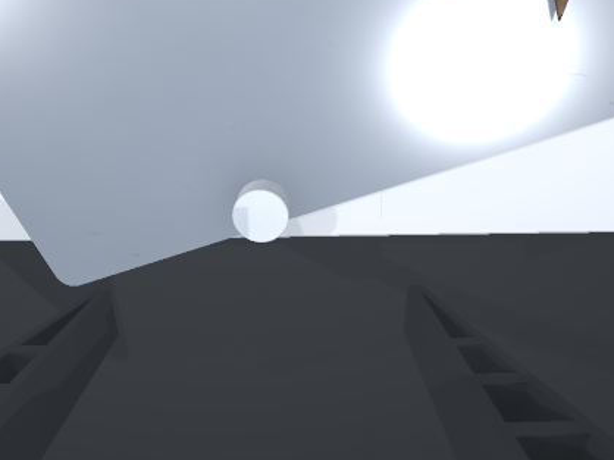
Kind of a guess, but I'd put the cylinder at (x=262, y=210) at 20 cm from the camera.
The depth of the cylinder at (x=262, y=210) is 21 cm.
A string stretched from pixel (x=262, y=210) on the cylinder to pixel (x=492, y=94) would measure 14 cm.
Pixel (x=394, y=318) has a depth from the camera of 111 cm.
